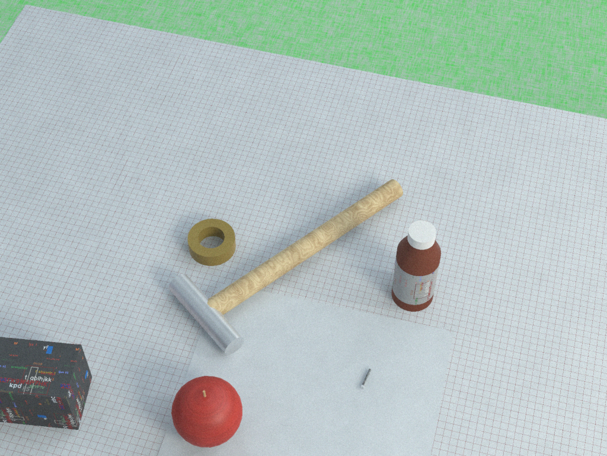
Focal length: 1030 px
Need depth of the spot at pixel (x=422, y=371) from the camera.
1145mm.
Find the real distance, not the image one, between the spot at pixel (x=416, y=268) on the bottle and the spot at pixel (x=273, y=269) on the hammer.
175mm.
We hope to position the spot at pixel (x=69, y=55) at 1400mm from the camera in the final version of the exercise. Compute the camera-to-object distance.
1447mm.
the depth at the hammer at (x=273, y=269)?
1199mm.
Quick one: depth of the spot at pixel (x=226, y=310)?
1175mm.
